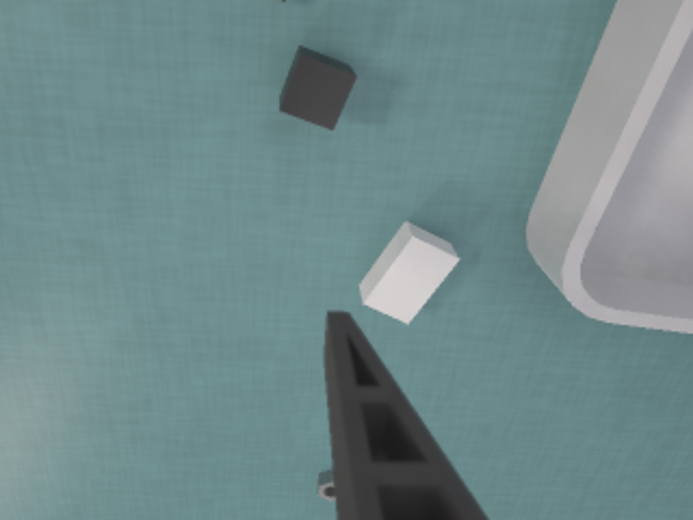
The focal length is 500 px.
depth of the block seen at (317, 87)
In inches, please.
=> 7.1 in.
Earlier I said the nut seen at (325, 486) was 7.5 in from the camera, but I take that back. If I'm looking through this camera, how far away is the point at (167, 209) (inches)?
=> 8.8 in.
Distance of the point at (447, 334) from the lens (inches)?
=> 11 in.
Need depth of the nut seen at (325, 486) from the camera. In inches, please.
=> 12.7 in.
